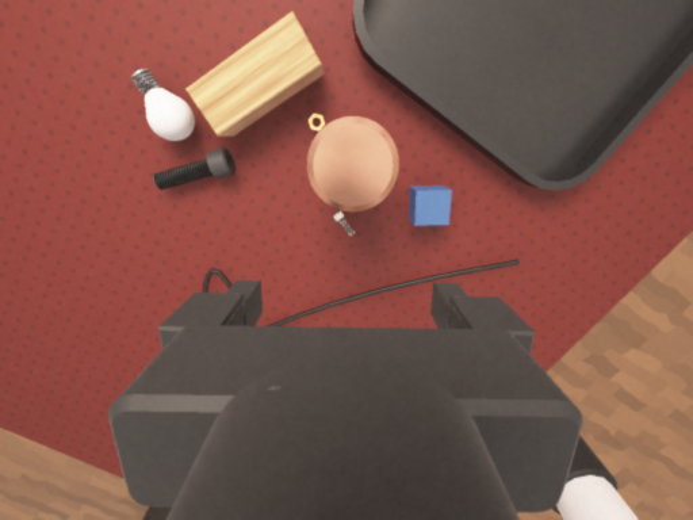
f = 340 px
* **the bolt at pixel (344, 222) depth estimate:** 33.2 centimetres
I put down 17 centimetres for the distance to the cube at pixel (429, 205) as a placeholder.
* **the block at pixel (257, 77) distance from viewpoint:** 25.7 centimetres
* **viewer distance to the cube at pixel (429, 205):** 30.1 centimetres
